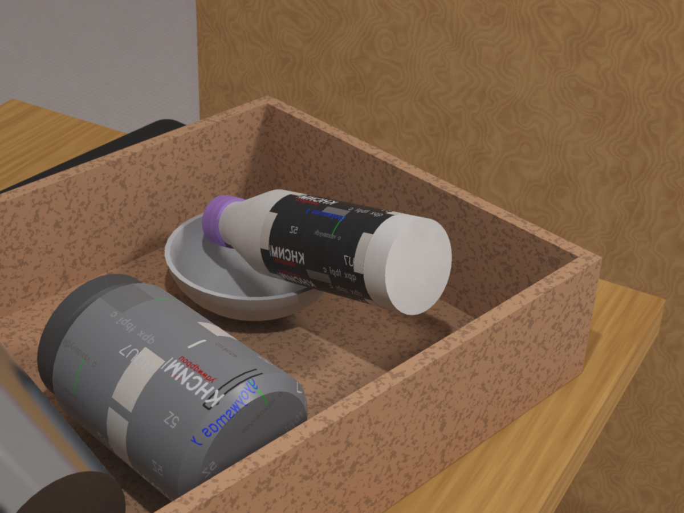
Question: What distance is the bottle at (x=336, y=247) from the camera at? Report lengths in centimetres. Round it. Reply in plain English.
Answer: 62 centimetres or so.

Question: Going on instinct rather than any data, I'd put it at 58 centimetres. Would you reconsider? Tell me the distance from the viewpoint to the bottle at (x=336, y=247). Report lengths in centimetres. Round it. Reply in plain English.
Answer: The depth is 62 centimetres.

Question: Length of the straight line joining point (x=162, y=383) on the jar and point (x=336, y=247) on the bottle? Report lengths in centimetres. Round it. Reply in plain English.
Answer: Close to 13 centimetres.

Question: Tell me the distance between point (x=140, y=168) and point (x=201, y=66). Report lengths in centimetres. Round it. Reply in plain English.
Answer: My estimate is 48 centimetres.

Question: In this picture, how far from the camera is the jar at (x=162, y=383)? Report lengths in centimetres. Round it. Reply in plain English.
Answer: About 53 centimetres from the camera.

